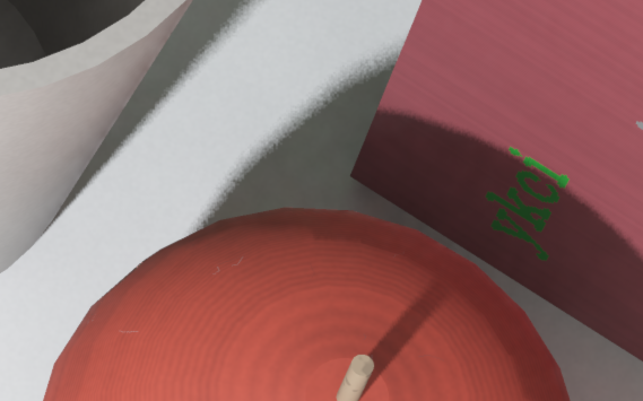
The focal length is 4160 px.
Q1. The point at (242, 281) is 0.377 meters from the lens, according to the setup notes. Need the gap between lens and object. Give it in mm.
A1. 377 mm from the camera.

